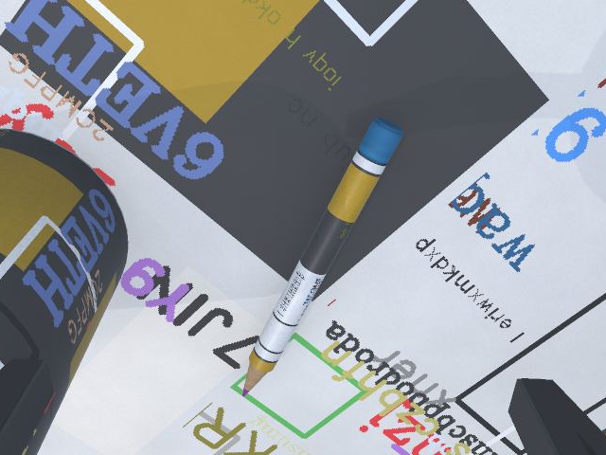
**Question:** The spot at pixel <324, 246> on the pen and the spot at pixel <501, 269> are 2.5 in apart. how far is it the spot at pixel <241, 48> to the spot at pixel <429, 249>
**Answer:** 3.5 in

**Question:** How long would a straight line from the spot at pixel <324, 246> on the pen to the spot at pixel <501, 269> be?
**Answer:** 2.5 in

